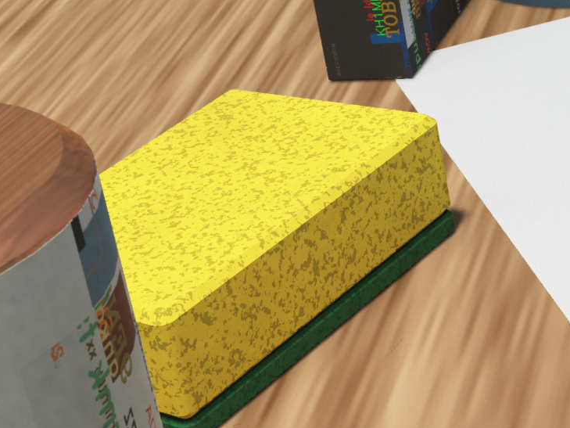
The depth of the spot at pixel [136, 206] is 44.6 centimetres.
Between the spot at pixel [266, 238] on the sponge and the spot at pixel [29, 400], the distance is 15.6 centimetres.
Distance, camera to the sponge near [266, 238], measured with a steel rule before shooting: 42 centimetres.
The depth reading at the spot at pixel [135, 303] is 40.3 centimetres.
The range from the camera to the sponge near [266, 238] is 42 centimetres.
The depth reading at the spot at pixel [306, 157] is 45.4 centimetres.
